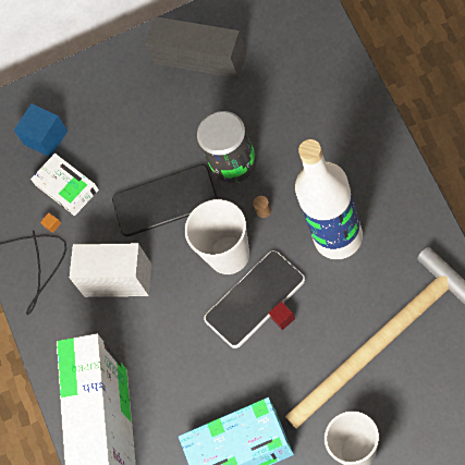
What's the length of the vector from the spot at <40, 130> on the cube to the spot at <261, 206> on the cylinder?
0.38 meters
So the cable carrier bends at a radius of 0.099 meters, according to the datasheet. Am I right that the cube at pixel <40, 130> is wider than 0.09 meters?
no
